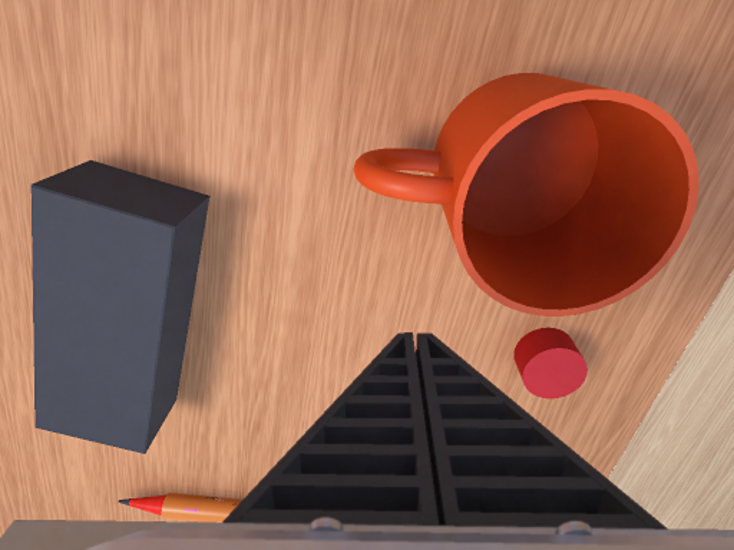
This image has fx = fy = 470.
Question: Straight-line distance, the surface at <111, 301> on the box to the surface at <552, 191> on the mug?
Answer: 21.8 cm

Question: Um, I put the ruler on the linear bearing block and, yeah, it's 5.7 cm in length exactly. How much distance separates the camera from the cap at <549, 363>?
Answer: 25.8 cm

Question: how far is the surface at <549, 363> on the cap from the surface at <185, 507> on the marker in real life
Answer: 26.7 cm

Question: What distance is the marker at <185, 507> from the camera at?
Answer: 33.3 cm

